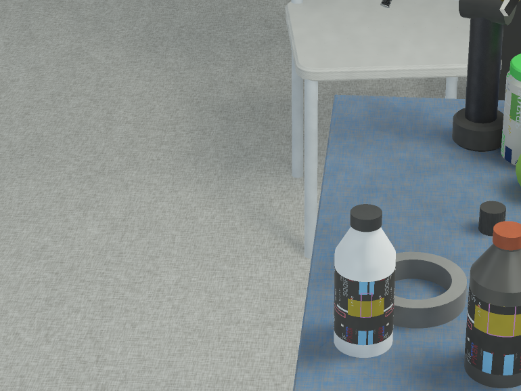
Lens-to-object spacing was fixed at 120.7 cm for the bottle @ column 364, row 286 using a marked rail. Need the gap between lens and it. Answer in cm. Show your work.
Distance from the camera = 120.7 cm (your figure)
Answer: 120.7 cm
